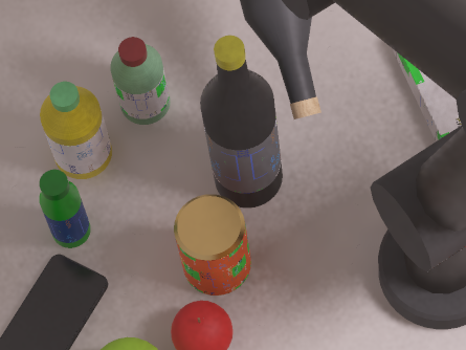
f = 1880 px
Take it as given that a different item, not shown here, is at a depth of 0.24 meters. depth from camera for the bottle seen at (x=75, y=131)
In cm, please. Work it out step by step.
Real size ≈ 6.3 cm
Edge pixels: (47, 138), (104, 121)
Size in pixels = √((104 − 47)² + (138 − 121)²) = 59 px
Depth = focal length × real size / size in pixels = 1880 × 6.3 / 59 = 200.7 cm
